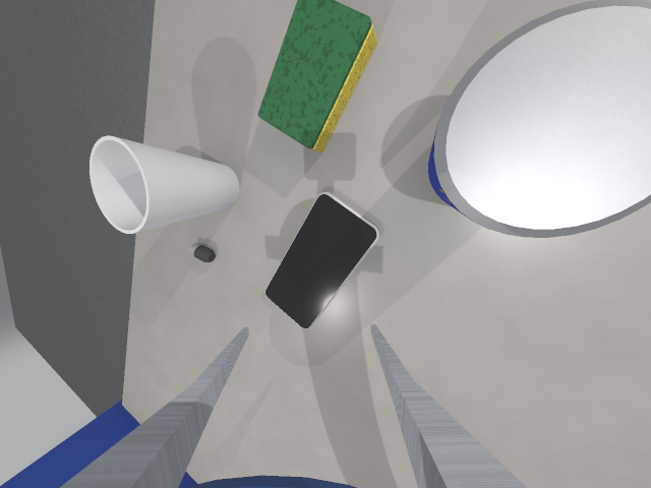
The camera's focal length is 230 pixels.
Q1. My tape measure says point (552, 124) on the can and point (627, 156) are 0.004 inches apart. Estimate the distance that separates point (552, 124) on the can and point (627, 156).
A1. About 0.9 inches, going by the photo. Is 0.004 inches a typo?

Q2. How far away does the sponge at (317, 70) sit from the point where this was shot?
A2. 6.9 inches

